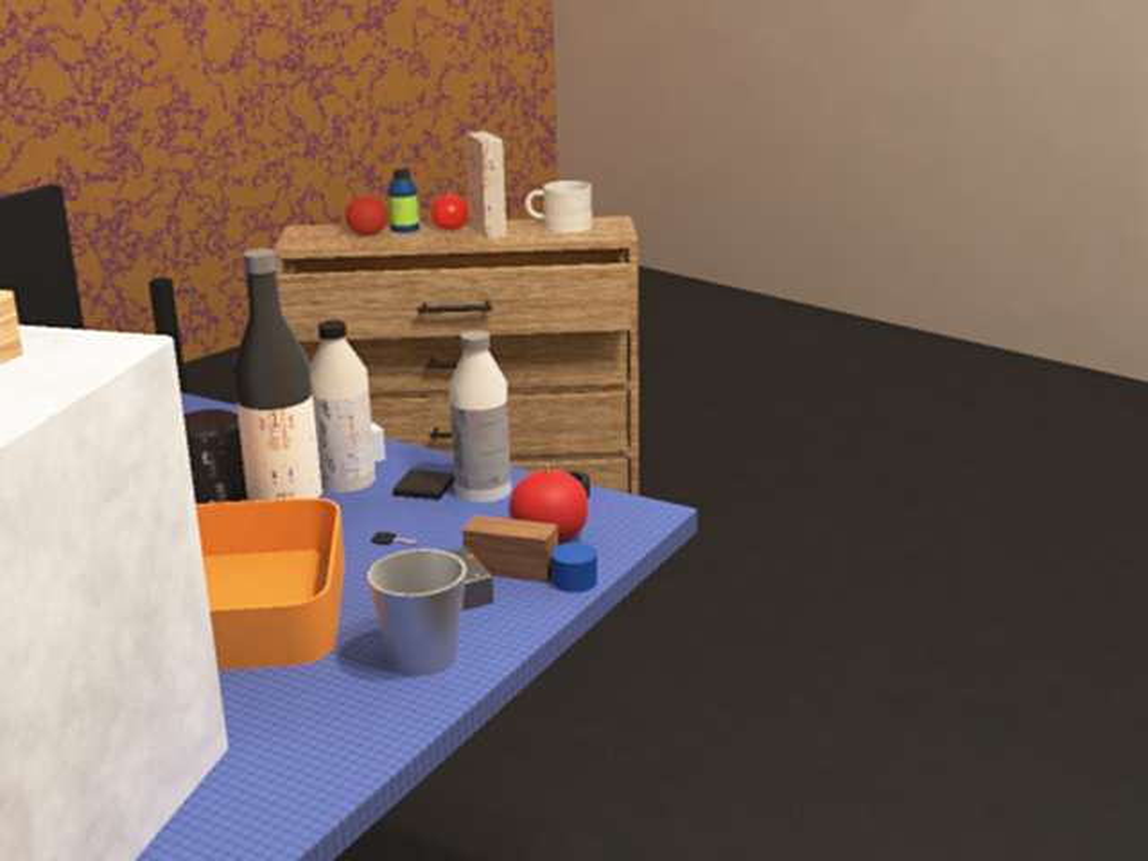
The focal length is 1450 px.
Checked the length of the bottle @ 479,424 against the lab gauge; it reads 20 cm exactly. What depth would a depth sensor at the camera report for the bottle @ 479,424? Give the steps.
Real size = 20.0 cm, as given
Edge pixels: (474, 330), (484, 500)
Size in the image = sqrt((484 - 474)^2 + (500 - 330)^2) = 170 px
Depth = focal length * real size / size in the image = 1450 * 20.0 / 170 = 170.6 cm
